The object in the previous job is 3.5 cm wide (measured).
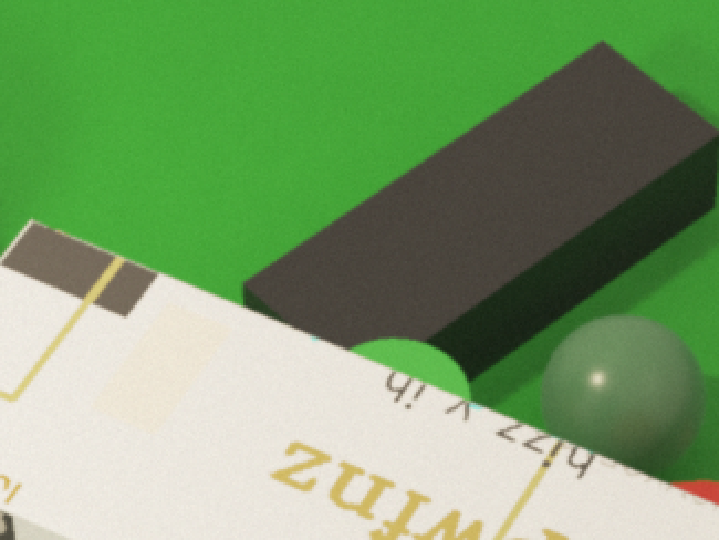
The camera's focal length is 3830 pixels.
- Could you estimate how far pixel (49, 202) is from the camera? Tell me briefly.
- I'd say 98.2 cm.
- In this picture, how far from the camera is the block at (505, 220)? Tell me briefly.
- I'd estimate 93.8 cm.
